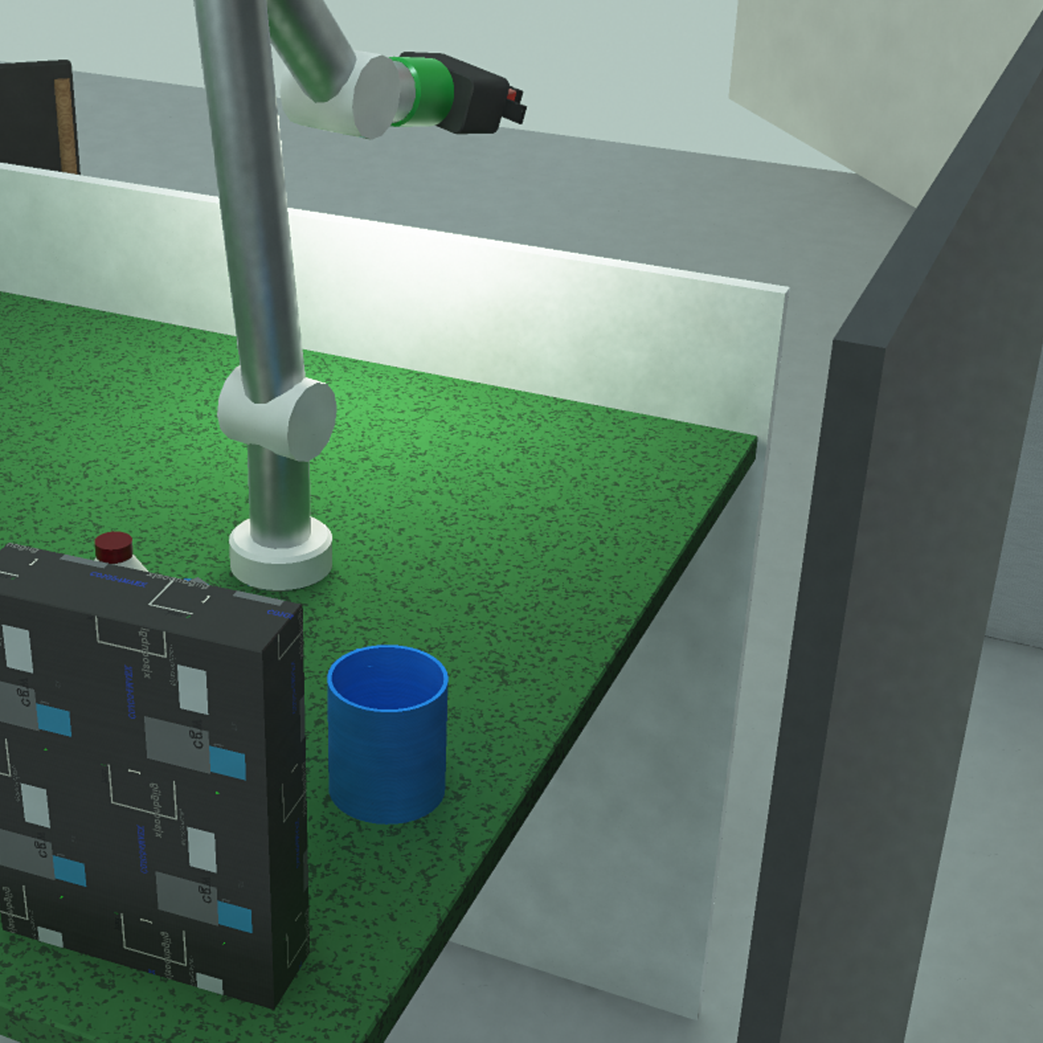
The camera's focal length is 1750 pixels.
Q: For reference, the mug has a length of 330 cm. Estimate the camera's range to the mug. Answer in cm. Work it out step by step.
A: 330 cm can't be right, so I'll go by the picture.
Real span ≈ 13.2 cm
Opposite edges: (387, 645), (387, 823)
Span in the image = 823 − 645 = 178 px
Depth = focal length × real span / span in the image = 1750 × 13.2 / 178 = 129.8 cm
